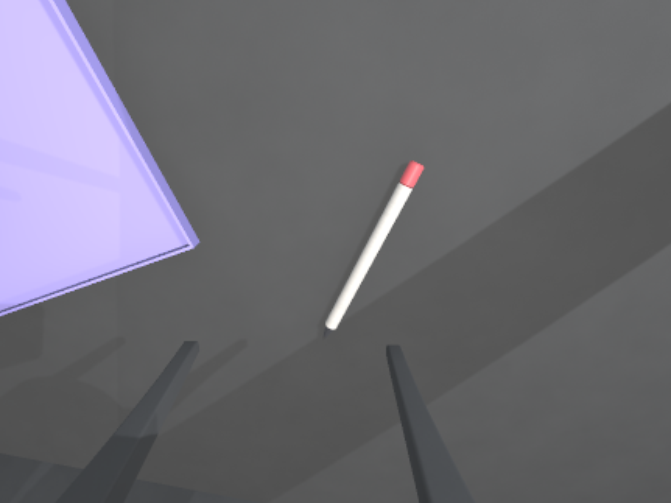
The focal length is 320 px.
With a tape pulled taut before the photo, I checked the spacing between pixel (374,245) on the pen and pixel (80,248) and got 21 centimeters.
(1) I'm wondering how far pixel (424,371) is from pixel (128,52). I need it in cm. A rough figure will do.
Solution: 30 centimeters
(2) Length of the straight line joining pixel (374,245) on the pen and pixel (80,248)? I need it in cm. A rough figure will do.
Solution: 21 centimeters
